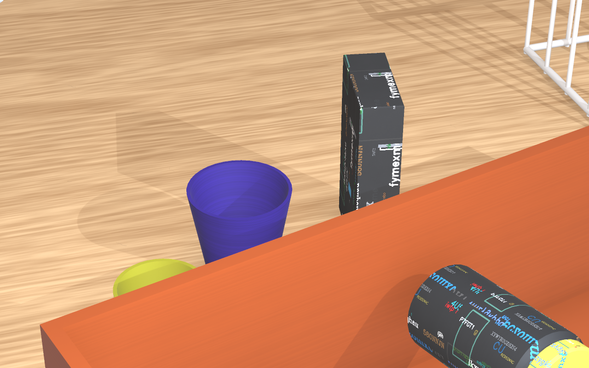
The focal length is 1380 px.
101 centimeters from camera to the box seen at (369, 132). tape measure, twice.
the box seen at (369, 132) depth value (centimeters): 101
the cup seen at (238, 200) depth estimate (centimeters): 109
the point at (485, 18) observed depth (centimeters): 143
